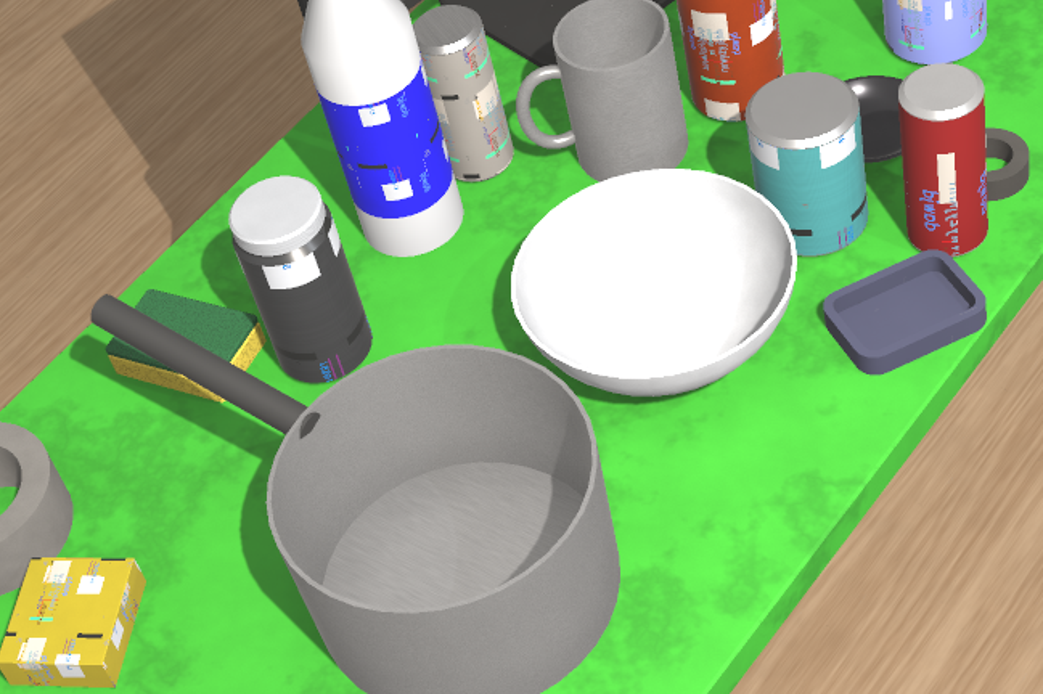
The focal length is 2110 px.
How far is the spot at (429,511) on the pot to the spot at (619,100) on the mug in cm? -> 33
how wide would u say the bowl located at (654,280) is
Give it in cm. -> 19
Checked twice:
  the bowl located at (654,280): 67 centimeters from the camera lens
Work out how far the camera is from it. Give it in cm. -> 67
